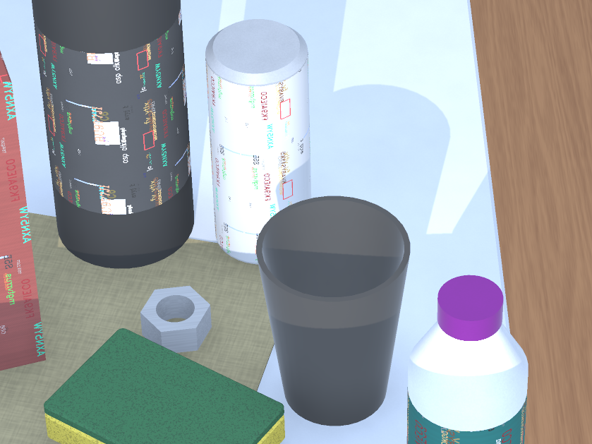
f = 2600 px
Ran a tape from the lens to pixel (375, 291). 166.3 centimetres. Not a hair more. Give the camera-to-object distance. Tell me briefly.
The camera is separated from pixel (375, 291) by 166.3 centimetres.
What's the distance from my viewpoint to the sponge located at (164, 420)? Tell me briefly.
The z-distance from the camera to the sponge located at (164, 420) is 171.8 centimetres.
